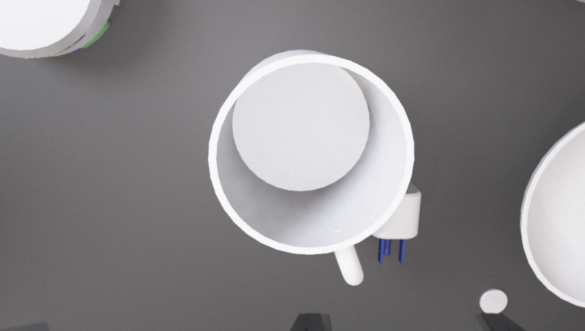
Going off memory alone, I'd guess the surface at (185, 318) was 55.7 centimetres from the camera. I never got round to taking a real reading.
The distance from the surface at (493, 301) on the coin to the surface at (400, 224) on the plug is 10.3 centimetres.
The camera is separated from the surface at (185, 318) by 31.5 centimetres.
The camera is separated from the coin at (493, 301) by 31.8 centimetres.
